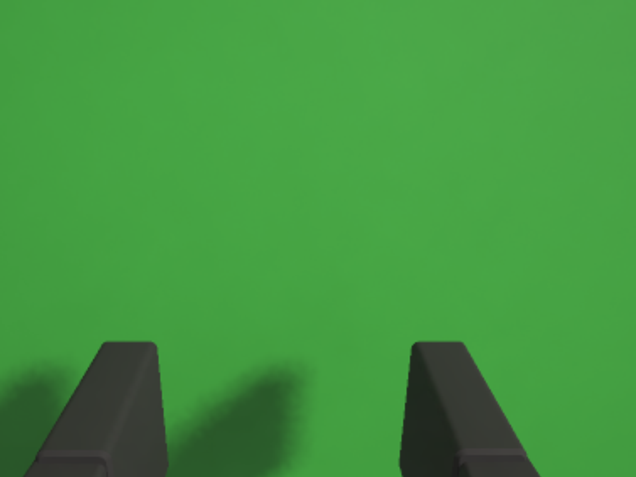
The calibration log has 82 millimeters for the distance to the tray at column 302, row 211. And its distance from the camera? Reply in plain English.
The answer is 82 millimeters.
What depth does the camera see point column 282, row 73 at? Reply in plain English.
Depth: 74 millimeters.
